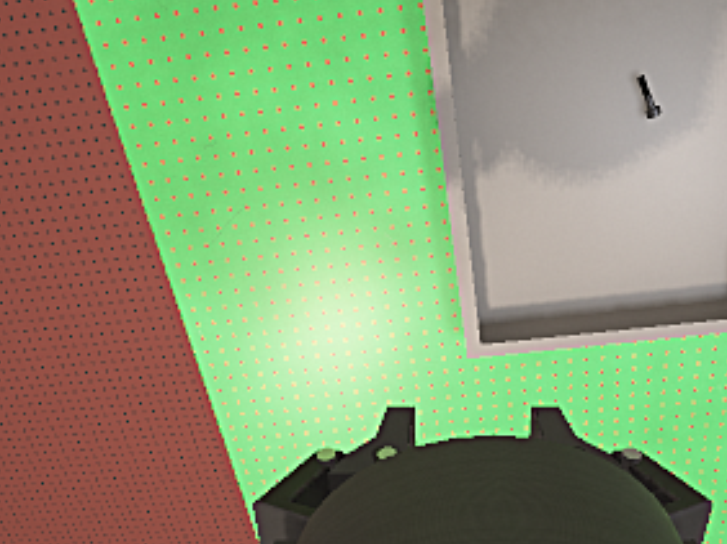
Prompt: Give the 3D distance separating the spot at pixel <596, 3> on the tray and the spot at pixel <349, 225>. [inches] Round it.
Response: 5 inches

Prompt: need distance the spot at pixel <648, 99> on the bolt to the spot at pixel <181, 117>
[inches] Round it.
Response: 8 inches

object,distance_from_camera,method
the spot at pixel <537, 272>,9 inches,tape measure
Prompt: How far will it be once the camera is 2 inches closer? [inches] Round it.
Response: 7 inches

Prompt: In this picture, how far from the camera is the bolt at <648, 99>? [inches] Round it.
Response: 8 inches

